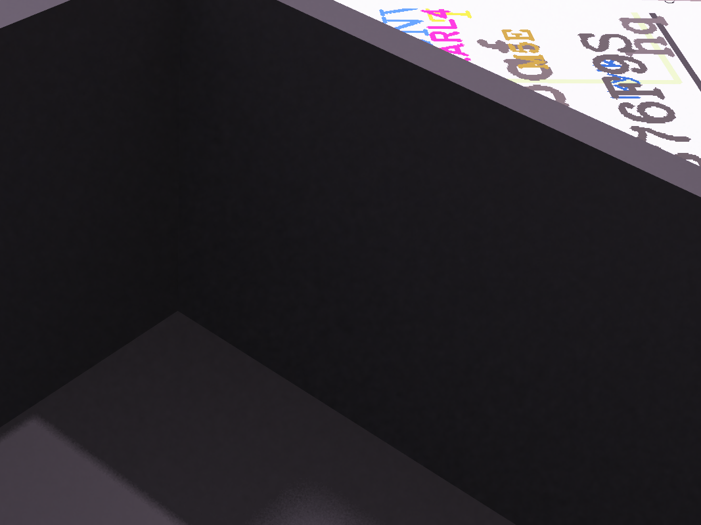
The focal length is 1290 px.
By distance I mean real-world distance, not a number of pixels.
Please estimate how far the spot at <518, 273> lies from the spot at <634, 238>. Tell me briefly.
I get 3.4 cm.

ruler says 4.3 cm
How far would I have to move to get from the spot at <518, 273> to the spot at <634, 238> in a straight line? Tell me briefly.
According to the information above, 4.3 cm.

